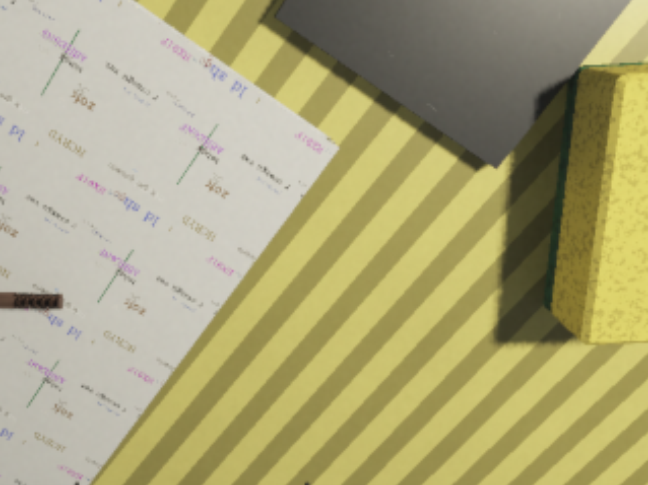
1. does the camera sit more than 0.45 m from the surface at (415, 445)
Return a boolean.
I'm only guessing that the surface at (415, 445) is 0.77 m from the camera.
false
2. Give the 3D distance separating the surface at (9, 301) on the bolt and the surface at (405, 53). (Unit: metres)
The vector from the surface at (9, 301) on the bolt to the surface at (405, 53) has a length of 0.159 m.
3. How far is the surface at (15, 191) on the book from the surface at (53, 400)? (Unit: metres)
Going straight from the surface at (15, 191) on the book to the surface at (53, 400) covers 0.083 m.
